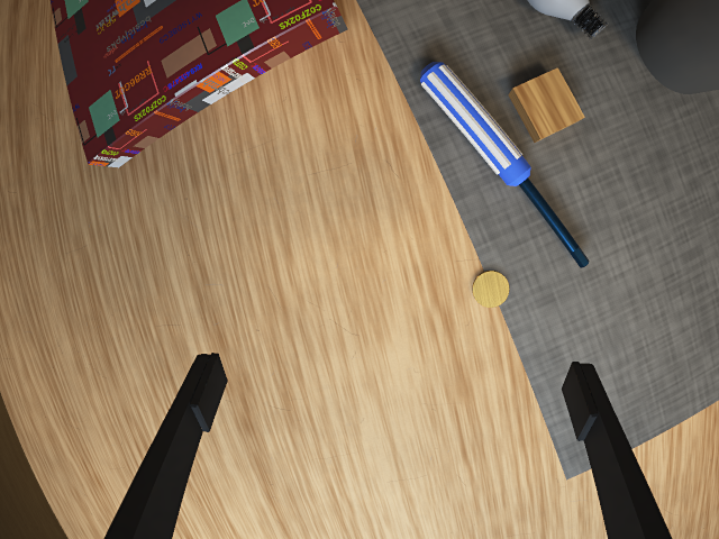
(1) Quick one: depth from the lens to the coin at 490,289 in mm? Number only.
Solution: 216
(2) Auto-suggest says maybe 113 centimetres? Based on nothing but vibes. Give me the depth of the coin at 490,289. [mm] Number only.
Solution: 216
